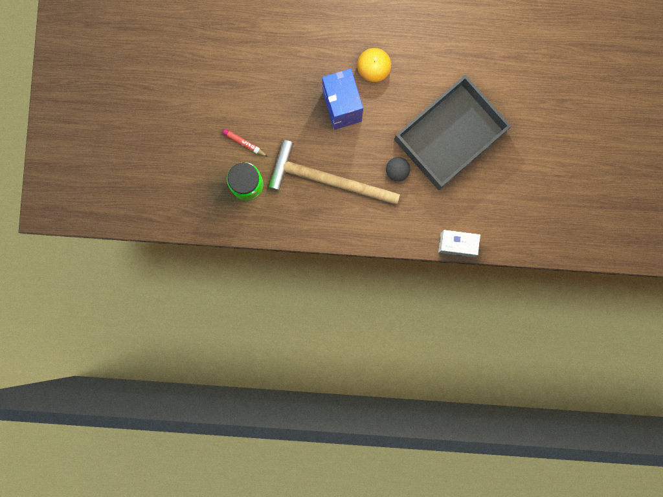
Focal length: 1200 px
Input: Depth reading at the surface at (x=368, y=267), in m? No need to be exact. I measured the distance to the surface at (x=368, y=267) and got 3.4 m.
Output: 3.4 m
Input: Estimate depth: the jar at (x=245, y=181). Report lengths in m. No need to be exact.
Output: Approximately 2.5 m
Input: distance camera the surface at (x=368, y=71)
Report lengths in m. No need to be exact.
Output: Approximately 2.6 m
